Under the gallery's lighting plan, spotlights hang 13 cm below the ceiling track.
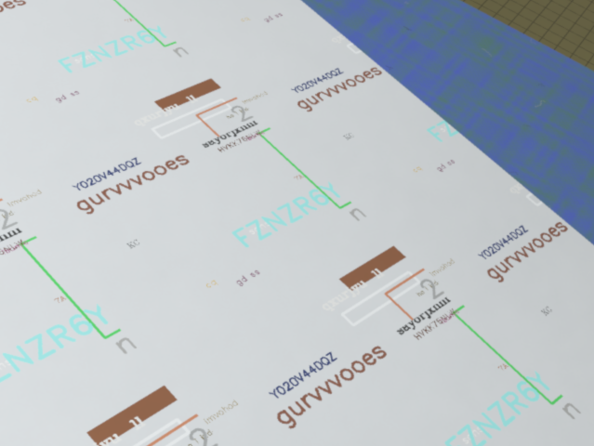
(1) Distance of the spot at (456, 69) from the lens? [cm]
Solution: About 40 cm.
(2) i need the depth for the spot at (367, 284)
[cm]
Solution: About 31 cm.
